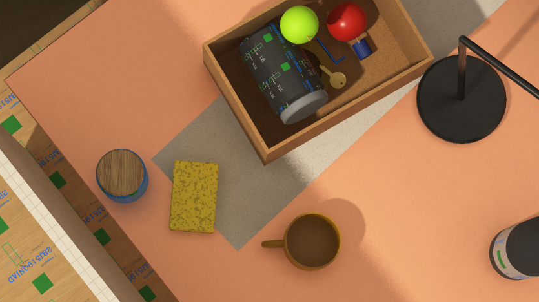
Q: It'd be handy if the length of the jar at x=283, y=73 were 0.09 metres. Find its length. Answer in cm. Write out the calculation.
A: Depth: about 254.0 cm
Edge pixels: (257, 30), (309, 114)
Apparent size = sqrt((309 - 257)^2 + (114 - 30)^2) = 99 px
Focal length: about 1610 px
Real size = depth * apparent size / focal length = 254.0 * 99 / 1610 = 15.6 cm
